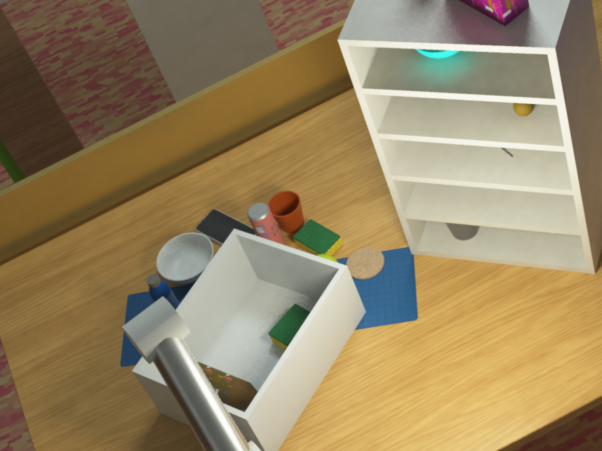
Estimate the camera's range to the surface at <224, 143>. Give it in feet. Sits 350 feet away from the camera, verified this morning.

That 350 feet doesn't fit this picture. I'd estimate 11 feet.

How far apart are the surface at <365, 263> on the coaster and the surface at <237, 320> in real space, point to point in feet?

1 foot

